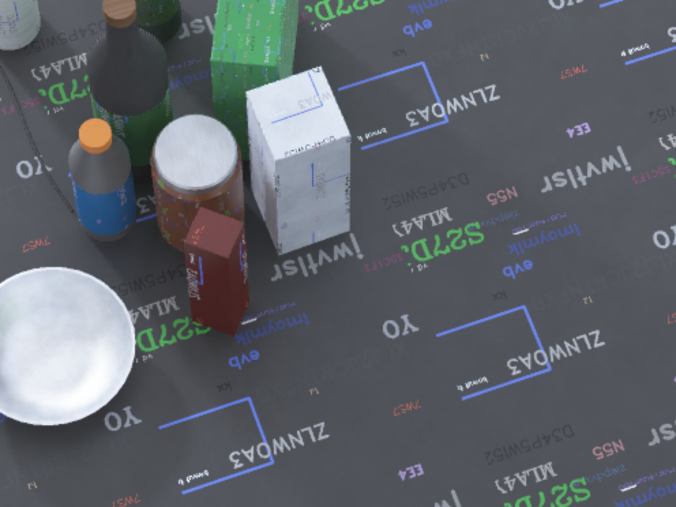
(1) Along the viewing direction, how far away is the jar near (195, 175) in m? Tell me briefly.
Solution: Somewhere near 2.87 meters.
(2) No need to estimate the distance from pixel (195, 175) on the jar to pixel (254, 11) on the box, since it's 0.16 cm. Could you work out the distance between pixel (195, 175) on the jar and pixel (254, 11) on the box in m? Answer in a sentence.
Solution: 0.16 cm can't be right. It looks like about 0.16 meters.
